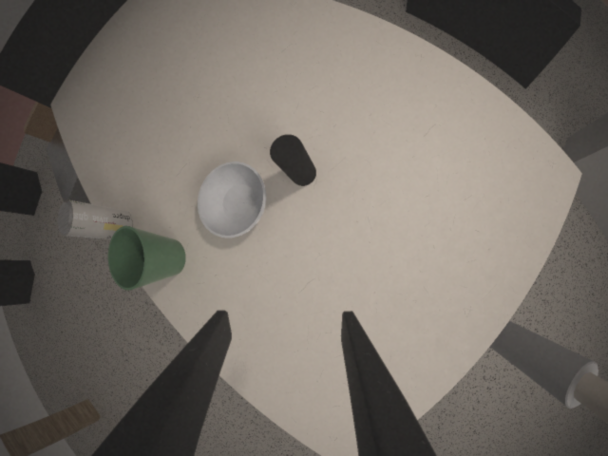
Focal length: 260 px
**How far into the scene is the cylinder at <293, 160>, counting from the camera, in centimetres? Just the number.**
24.9

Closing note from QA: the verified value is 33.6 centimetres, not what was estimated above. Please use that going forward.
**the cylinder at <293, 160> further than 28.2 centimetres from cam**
yes

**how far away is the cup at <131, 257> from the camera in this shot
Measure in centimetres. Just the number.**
42.8

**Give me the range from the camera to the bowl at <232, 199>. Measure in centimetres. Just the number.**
46.9

